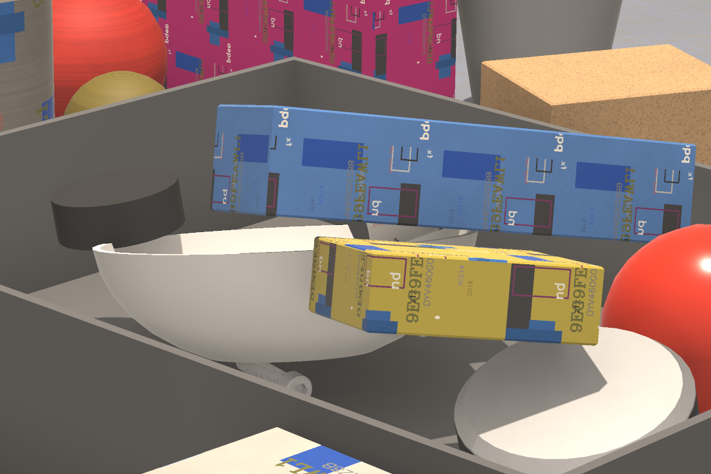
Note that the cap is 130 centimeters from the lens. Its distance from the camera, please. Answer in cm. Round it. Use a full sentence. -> Seen from the camera, the cap lies at a depth of 130 centimeters.
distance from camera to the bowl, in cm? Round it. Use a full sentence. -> The distance between the lens and the bowl is 121 centimeters.
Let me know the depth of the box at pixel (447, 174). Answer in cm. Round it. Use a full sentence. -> The distance between the lens and the box at pixel (447, 174) is 122 centimeters.
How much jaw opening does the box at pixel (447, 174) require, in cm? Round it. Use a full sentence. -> Edge to edge, the box at pixel (447, 174) spans 4 centimeters.
